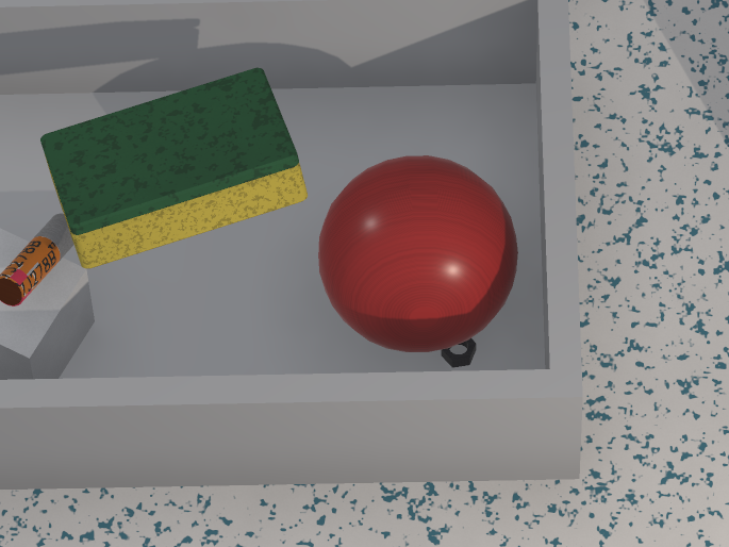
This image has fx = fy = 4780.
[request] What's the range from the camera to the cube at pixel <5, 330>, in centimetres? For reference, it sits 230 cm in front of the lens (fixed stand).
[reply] 230 cm.
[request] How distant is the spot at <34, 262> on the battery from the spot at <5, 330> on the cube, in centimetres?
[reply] Approximately 4 cm.
